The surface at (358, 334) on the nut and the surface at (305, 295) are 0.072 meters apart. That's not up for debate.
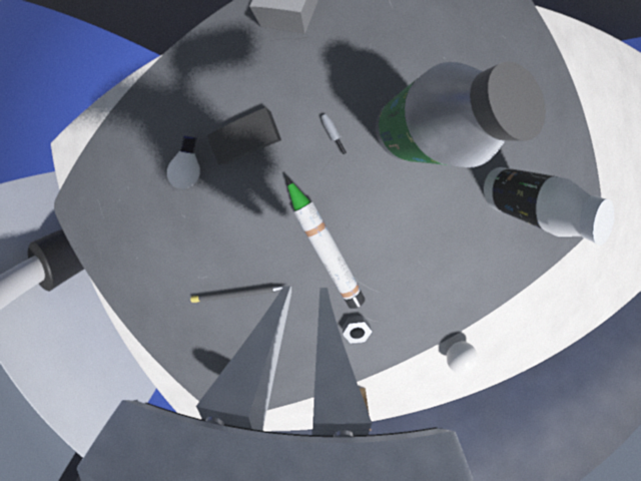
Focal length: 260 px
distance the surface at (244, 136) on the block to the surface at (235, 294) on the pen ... 0.152 meters.
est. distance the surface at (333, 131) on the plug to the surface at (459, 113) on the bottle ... 0.126 meters.
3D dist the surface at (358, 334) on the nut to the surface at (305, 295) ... 0.072 meters.
